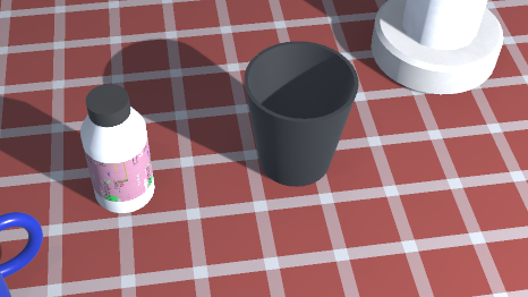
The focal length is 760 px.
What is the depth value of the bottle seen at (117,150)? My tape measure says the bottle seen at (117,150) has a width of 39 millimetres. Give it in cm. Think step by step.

True size ≈ 3.9 cm (your figure)
Edges: (85, 156), (148, 140)
Apparent size = sqrt((148 - 85)^2 + (156 - 140)^2) = 65 px
Distance from the camera = focal length * true size / apparent size = 760 * 3.9 / 65 = 45.6 cm
